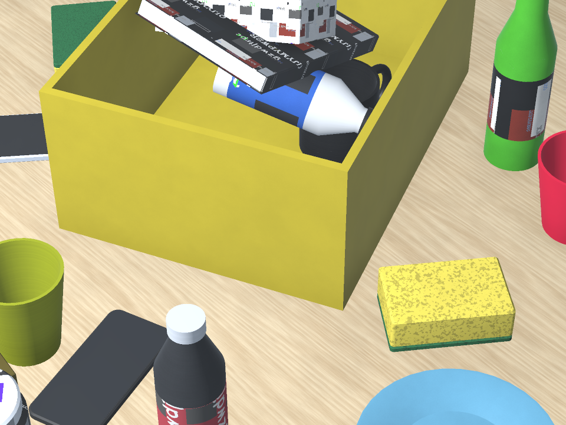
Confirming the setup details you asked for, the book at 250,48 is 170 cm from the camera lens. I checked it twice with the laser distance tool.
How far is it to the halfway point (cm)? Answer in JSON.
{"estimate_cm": 85}
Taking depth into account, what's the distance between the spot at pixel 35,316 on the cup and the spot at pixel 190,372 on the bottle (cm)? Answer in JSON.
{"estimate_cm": 26}
